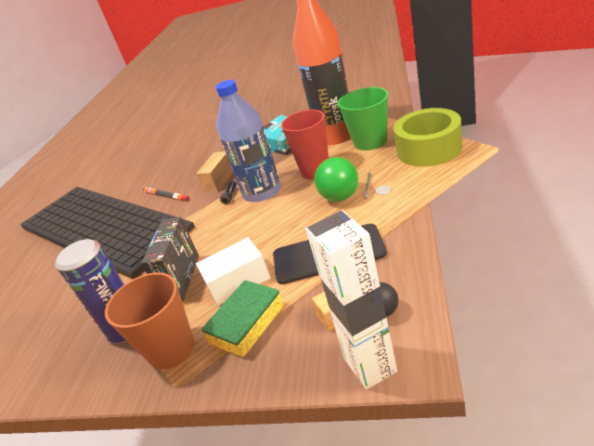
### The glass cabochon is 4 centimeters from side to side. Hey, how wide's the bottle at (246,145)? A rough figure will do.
The span of the bottle at (246,145) from edge to edge is 7 centimeters.

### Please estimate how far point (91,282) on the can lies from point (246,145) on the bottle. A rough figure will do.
The direct distance between point (91,282) on the can and point (246,145) on the bottle works out to 31 centimeters.

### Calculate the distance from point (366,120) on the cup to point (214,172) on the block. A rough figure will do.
The Euclidean distance from point (366,120) on the cup to point (214,172) on the block measures 27 centimeters.

